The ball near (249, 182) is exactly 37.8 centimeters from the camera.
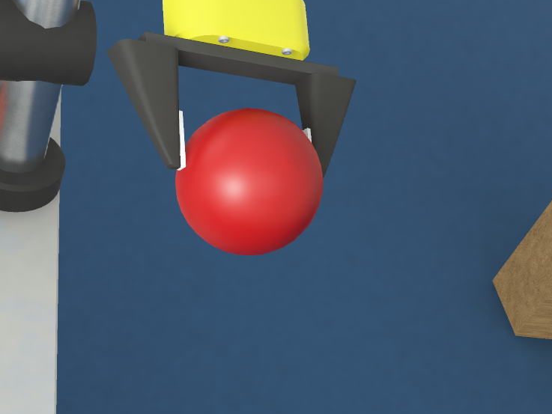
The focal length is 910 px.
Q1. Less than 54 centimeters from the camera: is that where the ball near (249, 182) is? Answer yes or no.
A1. Yes.

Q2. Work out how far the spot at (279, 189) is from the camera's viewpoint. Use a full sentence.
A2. The distance from the camera to the spot at (279, 189) is 38.1 centimeters.

